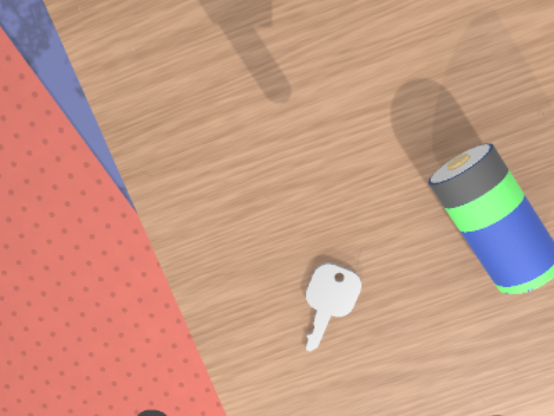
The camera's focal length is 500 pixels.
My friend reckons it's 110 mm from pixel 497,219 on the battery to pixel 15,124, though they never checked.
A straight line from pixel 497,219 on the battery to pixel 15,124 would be 1209 mm long.
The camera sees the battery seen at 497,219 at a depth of 167 mm.
